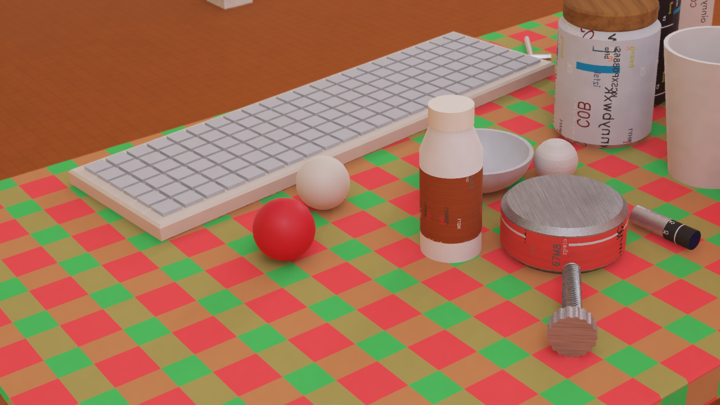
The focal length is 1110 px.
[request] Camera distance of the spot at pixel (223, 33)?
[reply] Maybe 3.06 metres.
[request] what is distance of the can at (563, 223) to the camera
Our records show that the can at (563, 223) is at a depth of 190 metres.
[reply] About 0.722 metres, going by the photo. Is 190 metres a typo?
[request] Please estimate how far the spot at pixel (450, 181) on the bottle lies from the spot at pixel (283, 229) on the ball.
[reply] That's roughly 0.114 metres.
